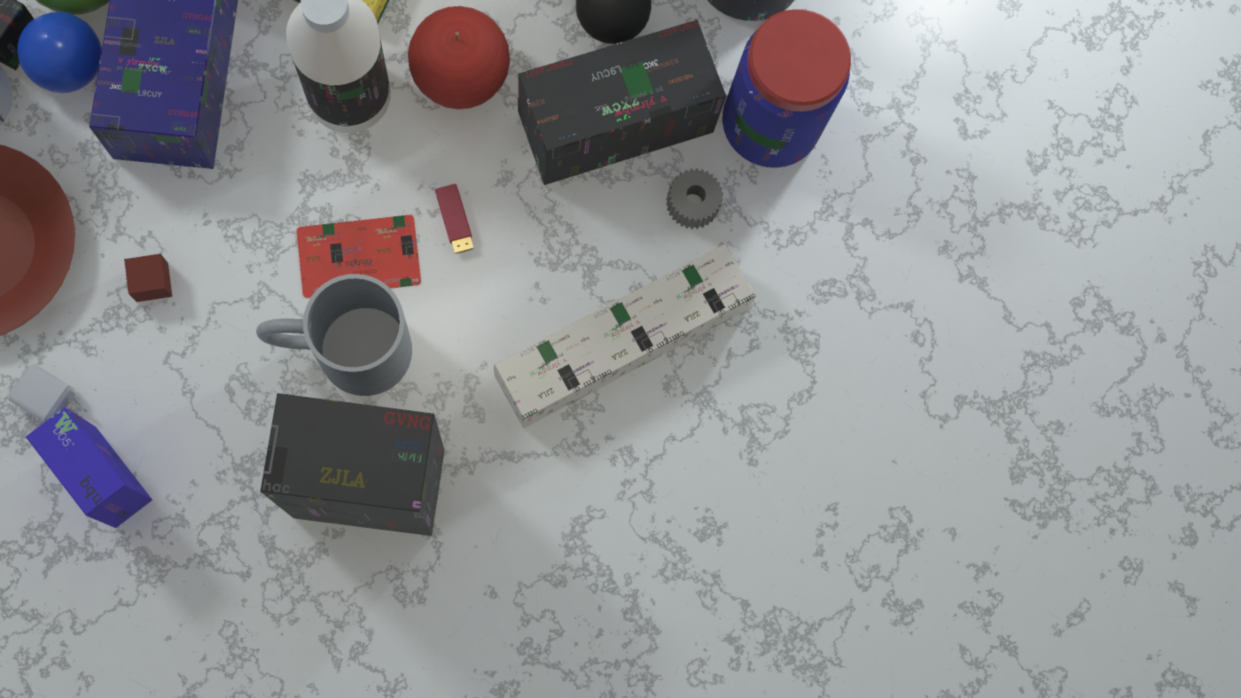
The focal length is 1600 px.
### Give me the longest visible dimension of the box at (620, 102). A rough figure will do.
around 14 cm

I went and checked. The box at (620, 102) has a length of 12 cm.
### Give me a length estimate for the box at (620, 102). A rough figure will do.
12 cm

